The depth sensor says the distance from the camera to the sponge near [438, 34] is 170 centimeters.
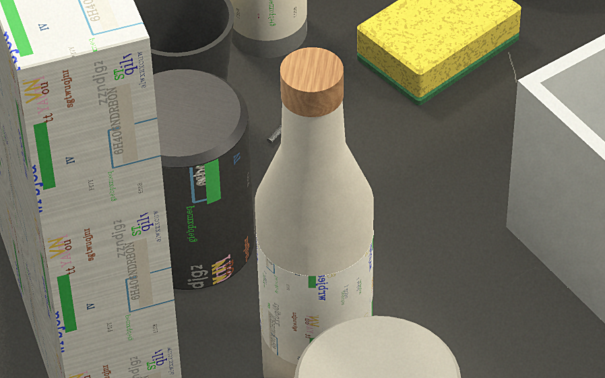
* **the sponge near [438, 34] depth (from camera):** 170 centimeters.
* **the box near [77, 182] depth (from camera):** 127.3 centimeters.
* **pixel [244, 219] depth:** 155.5 centimeters.
